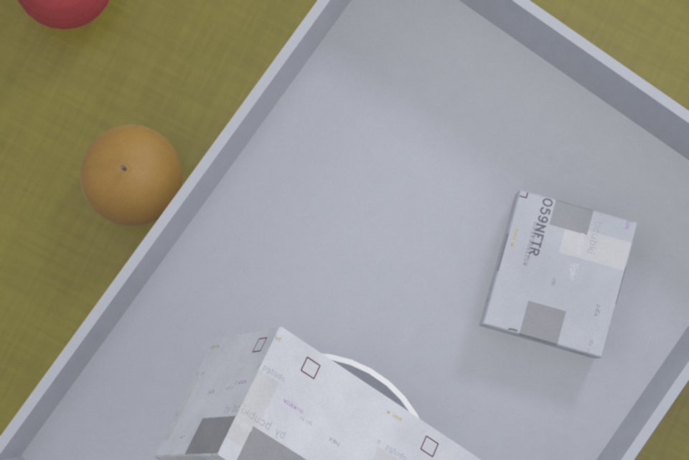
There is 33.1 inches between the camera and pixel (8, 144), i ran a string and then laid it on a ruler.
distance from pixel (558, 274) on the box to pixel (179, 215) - 7.8 inches
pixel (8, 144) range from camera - 33.1 inches
